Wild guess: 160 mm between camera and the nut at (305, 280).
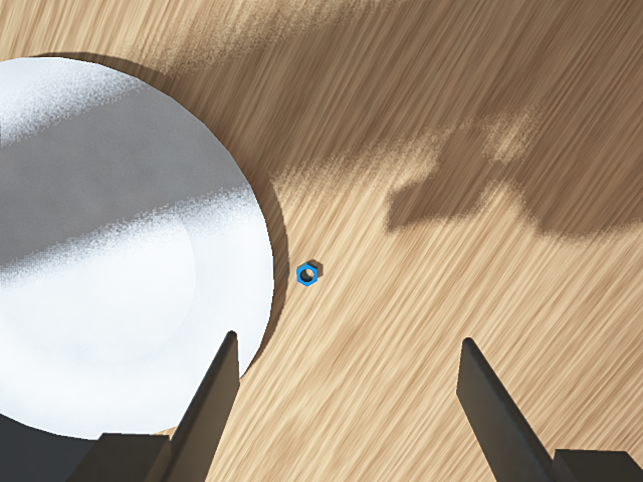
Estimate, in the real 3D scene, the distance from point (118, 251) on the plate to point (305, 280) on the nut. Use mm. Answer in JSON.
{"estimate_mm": 119}
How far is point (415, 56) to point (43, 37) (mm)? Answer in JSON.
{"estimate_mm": 210}
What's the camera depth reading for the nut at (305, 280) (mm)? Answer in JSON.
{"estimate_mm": 252}
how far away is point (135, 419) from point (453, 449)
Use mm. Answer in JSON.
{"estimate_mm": 224}
